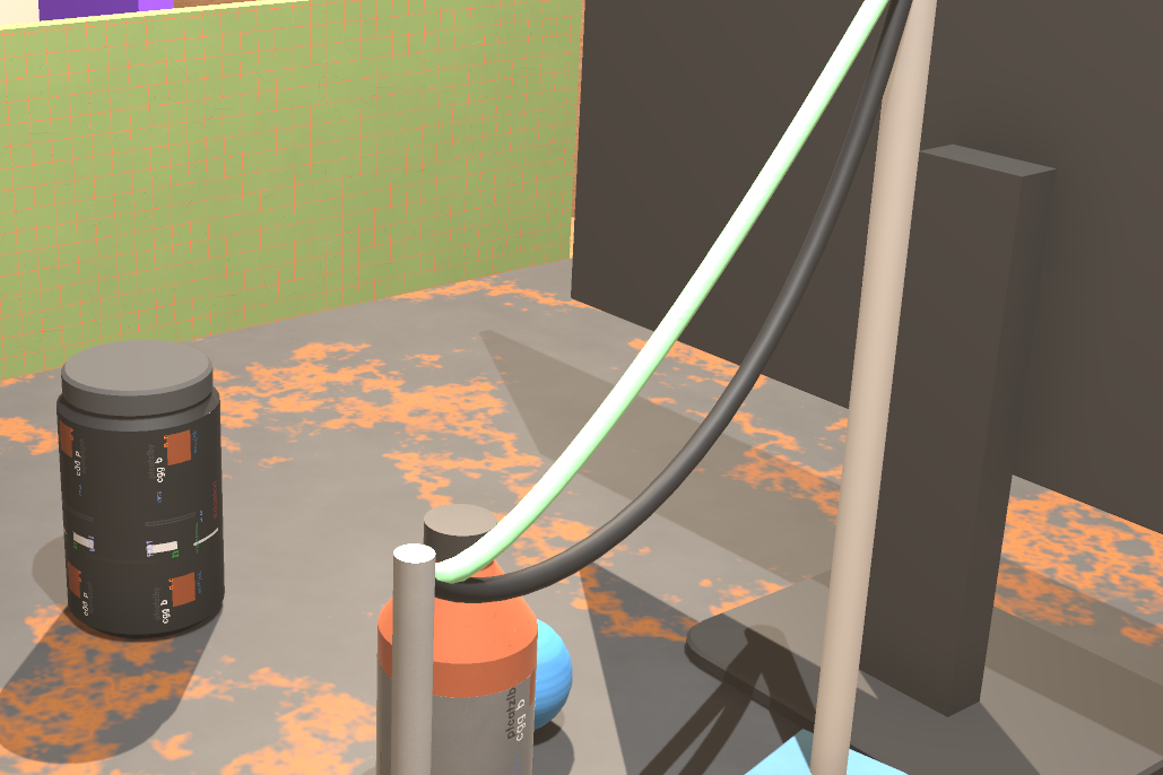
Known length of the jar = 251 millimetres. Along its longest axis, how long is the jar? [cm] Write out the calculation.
True size = 25.1 cm (your figure)
There's nothing to calculate: the length is 25.1 cm.
